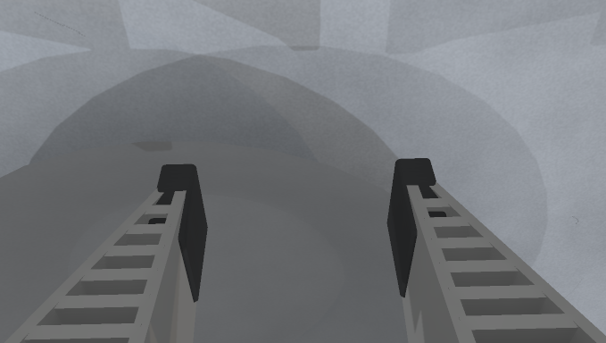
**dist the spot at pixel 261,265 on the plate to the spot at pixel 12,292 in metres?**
About 0.078 metres.

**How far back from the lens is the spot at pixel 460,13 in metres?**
About 0.126 metres.

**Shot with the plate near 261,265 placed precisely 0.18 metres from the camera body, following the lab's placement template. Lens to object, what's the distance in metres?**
0.18 metres.

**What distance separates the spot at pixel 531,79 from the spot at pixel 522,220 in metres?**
About 0.055 metres.

